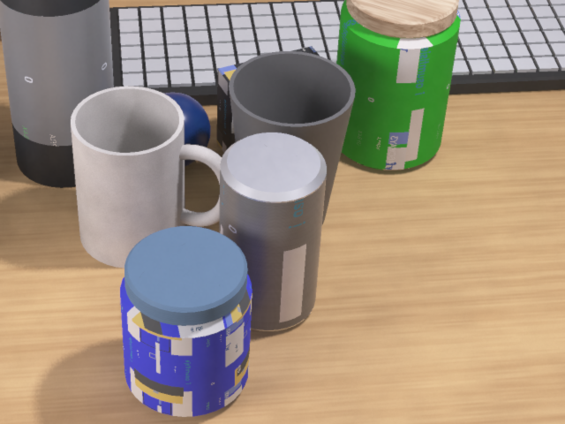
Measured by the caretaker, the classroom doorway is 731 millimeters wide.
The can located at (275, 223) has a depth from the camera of 785 millimeters.
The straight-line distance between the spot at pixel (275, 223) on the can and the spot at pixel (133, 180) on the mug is 112 millimeters.
